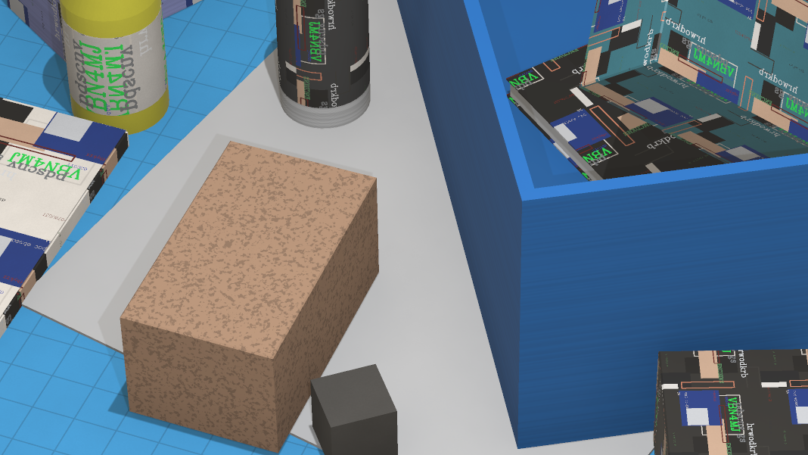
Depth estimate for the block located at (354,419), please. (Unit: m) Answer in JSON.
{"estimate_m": 1.61}

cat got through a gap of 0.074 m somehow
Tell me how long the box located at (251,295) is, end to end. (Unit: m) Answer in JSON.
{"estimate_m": 0.16}

